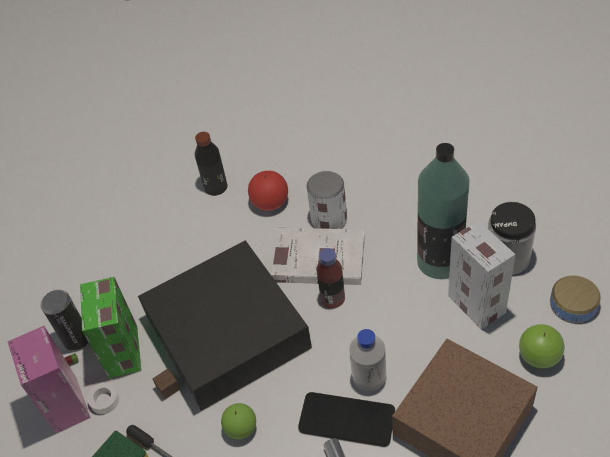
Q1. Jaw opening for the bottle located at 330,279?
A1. It's about 0.05 m across.

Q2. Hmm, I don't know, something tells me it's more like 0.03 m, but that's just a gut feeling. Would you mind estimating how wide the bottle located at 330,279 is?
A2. Maybe 0.05 m.

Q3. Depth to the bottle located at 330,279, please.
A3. Roughly 1.53 m.

